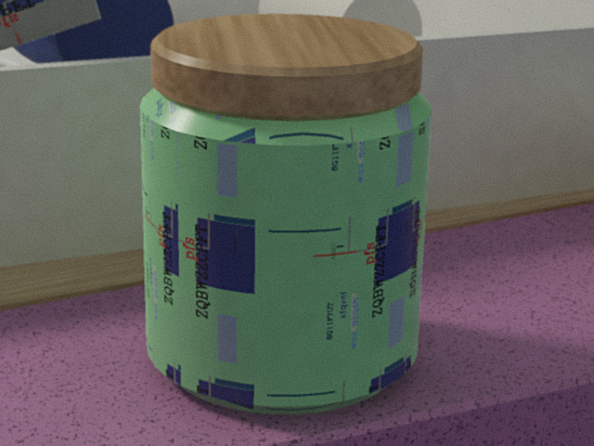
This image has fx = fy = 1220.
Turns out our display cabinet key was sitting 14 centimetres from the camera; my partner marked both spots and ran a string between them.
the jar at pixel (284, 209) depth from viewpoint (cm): 33.4
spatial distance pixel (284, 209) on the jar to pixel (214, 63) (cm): 4.4
